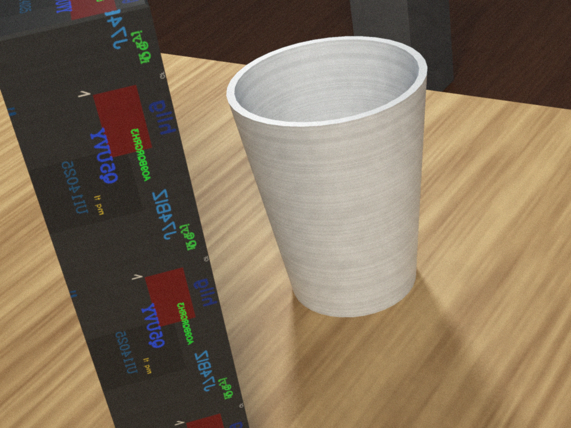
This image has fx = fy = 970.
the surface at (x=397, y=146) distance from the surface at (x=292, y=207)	4.6 centimetres
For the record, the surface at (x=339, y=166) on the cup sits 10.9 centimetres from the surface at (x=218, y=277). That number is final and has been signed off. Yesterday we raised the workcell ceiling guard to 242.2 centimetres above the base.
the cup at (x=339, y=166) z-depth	34.7 centimetres
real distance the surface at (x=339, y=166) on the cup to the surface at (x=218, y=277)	10.9 centimetres
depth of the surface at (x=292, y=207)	36.5 centimetres
